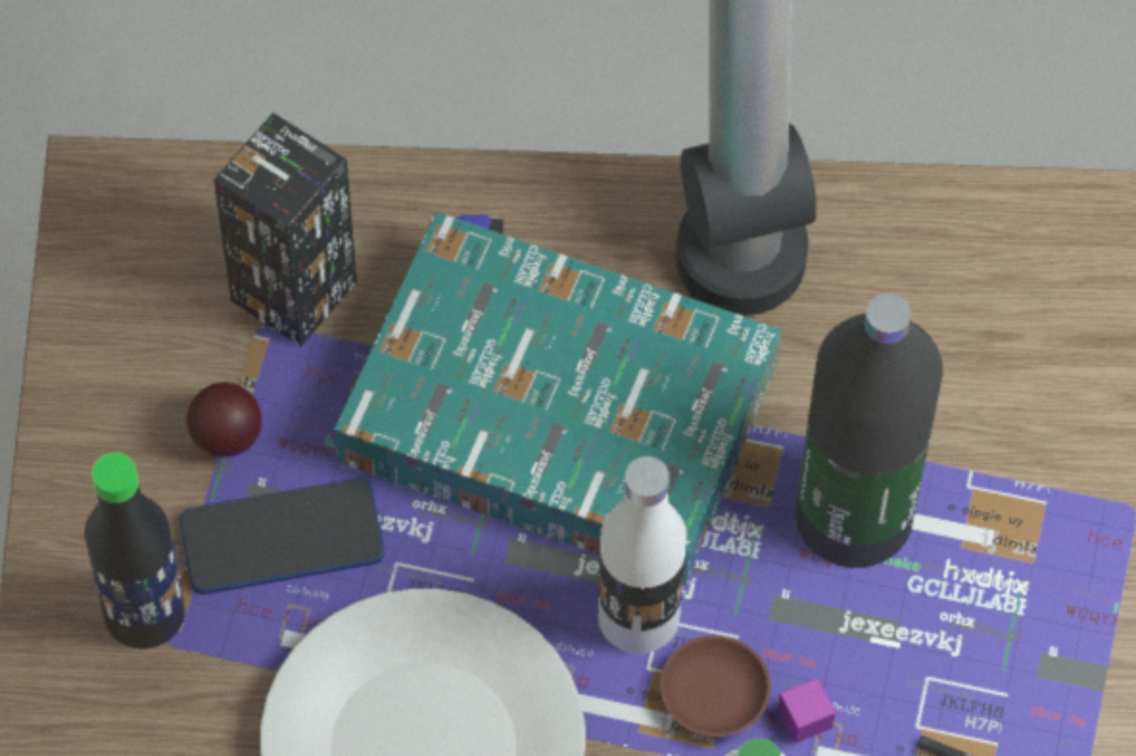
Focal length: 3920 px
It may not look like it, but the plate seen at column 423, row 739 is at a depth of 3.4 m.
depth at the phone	3.48 m
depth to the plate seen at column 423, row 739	3.4 m
